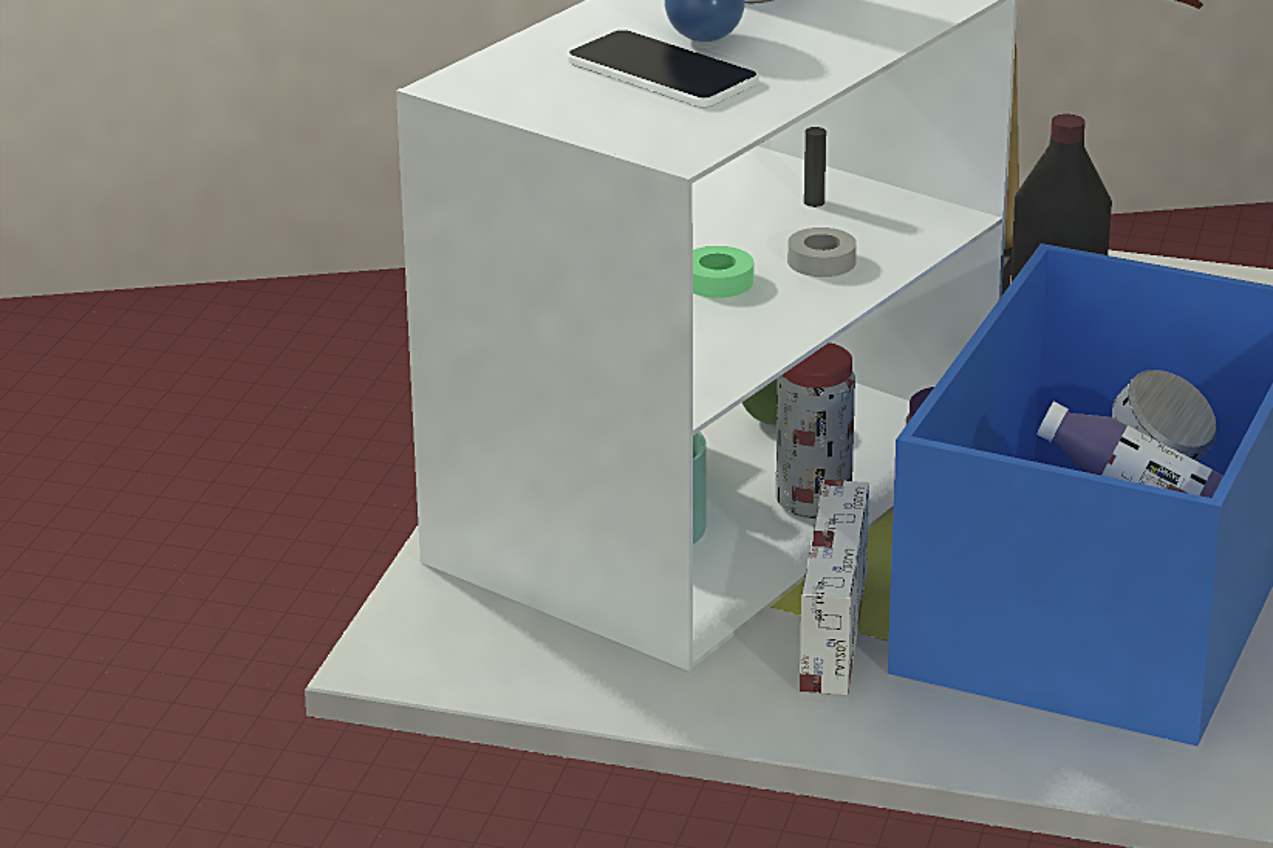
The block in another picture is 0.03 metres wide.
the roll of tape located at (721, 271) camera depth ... 2.51 metres
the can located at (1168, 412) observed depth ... 2.41 metres
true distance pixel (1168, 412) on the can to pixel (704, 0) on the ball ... 0.51 metres
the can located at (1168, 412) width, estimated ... 0.08 metres
